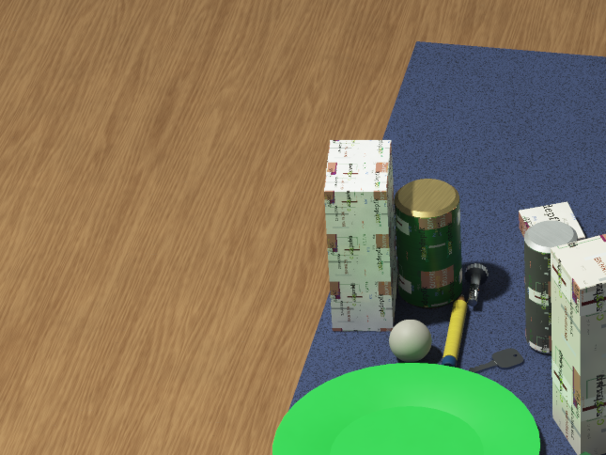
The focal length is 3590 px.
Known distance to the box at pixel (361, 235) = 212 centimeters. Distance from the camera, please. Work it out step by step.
Depth ~ 212.0 cm (from the question)
So the depth is 212.0 cm.
